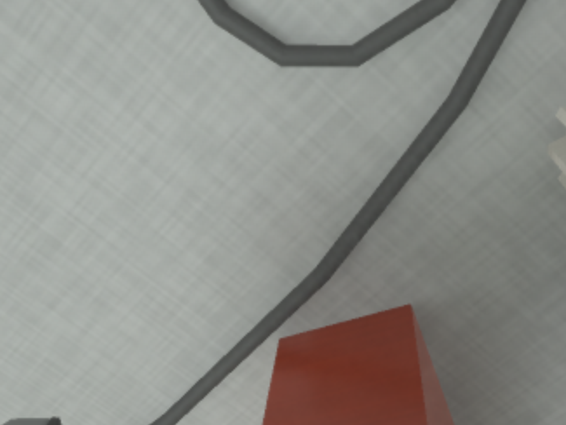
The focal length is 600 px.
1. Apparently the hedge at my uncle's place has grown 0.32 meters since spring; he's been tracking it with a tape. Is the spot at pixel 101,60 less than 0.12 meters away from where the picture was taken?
No
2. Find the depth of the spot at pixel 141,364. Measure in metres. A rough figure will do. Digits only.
0.19
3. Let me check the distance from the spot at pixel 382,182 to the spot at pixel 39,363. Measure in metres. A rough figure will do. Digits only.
0.12
